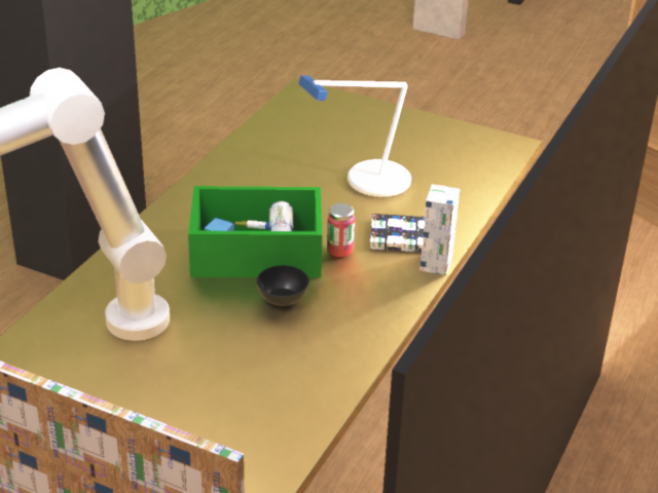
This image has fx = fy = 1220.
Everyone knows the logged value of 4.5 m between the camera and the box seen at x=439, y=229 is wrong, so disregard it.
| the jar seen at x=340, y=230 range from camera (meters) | 2.82 |
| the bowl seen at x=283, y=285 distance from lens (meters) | 2.76 |
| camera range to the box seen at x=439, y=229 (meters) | 2.75 |
